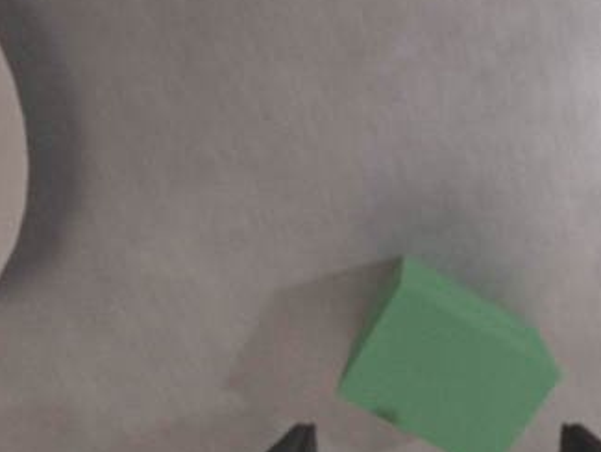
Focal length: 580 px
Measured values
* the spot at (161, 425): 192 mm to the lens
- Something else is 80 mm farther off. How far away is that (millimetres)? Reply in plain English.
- Going by the figure you gave, it's 272 mm.
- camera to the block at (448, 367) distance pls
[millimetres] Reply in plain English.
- The distance between the lens and the block at (448, 367) is 136 mm.
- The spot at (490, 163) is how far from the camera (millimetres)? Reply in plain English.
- The distance from the camera to the spot at (490, 163) is 158 mm.
